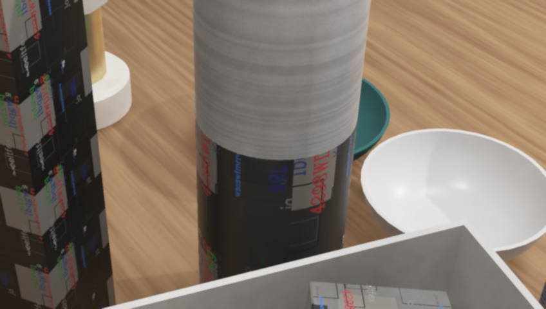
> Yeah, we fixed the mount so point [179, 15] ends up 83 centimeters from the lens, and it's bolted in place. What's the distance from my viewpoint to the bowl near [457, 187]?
Approximately 61.3 centimeters.
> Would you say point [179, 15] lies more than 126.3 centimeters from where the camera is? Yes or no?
No.
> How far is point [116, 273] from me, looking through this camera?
Approximately 54.4 centimeters.
